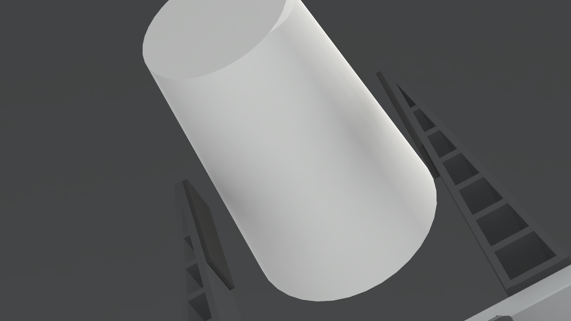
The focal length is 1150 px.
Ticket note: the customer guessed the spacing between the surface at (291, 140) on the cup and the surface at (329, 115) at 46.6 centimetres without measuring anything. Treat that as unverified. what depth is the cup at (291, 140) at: 38 centimetres.
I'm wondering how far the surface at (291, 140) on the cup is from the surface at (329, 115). 1.6 centimetres.
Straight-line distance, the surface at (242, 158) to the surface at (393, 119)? 169.7 centimetres.
